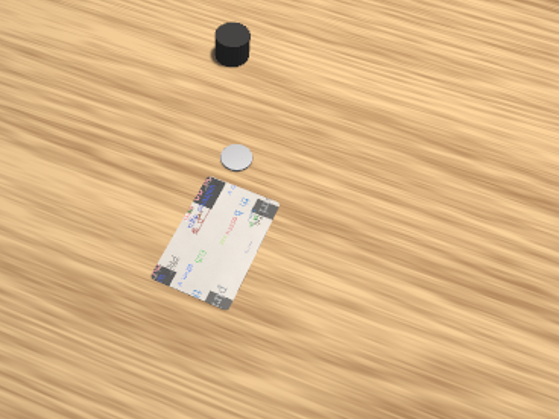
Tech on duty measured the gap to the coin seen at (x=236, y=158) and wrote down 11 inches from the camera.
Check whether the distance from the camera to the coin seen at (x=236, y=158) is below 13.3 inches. yes
